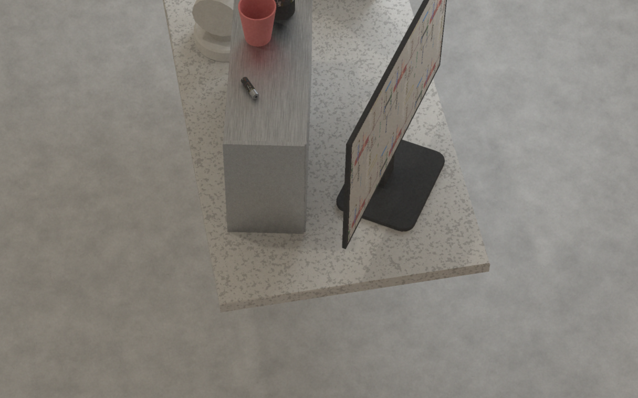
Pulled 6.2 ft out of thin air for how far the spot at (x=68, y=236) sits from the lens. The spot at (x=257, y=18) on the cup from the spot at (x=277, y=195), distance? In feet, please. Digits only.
1.2
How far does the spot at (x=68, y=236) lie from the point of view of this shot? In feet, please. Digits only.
13.5
